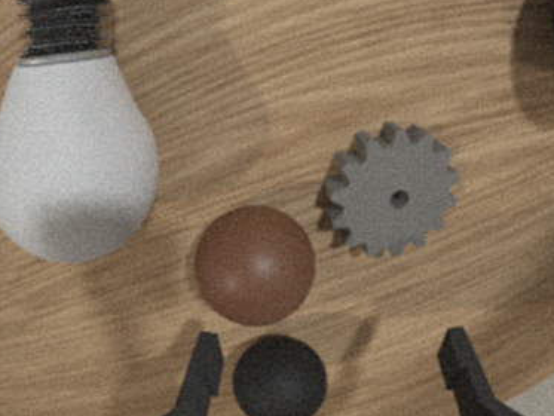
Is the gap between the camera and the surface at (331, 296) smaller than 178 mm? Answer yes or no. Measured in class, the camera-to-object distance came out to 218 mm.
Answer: No.
